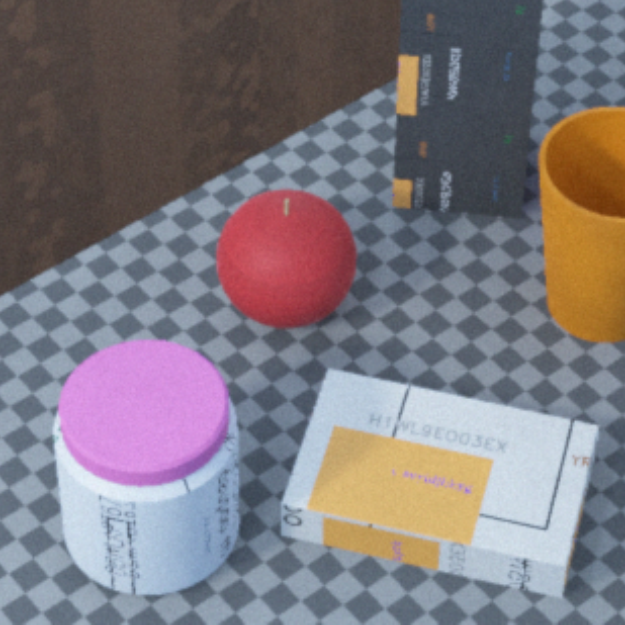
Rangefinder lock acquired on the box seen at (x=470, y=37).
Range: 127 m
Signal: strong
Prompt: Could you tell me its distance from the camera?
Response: Roughly 127 centimetres. The 127 m figure must have the wrong number or unit.

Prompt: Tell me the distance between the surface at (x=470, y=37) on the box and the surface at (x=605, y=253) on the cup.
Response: approx. 13.8 centimetres

